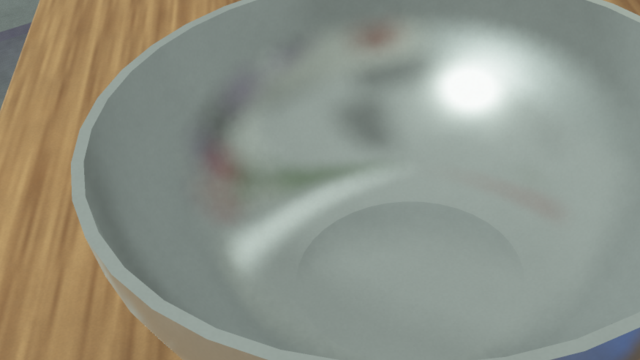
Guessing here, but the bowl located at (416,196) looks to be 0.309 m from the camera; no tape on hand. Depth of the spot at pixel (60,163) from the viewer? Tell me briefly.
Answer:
The range from the camera to the spot at pixel (60,163) is 0.313 m.
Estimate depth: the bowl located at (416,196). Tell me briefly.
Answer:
The bowl located at (416,196) is at a depth of 0.277 m.
